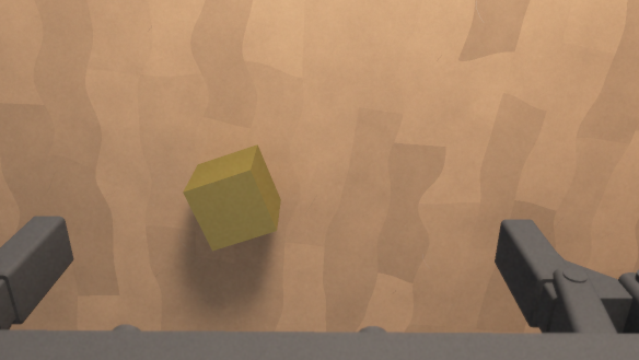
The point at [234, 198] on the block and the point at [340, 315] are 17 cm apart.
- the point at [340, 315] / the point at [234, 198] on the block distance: 17 cm
